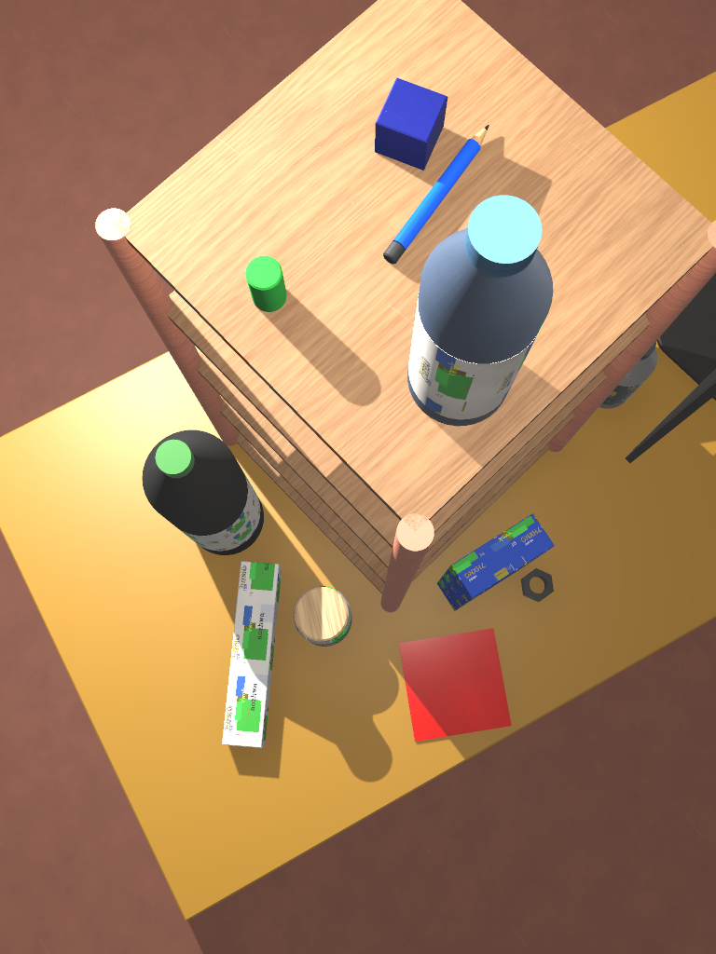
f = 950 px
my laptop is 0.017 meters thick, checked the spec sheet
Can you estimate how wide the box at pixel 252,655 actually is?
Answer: 0.05 meters
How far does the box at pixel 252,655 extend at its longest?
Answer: 0.2 meters
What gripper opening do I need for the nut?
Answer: 0.04 meters
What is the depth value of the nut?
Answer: 1.07 meters
